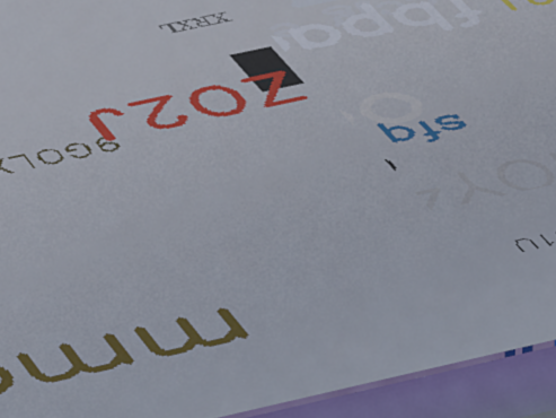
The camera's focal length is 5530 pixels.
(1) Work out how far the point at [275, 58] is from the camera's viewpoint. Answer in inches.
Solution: about 31.5in
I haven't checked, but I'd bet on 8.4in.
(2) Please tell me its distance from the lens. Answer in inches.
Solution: about 31.5in
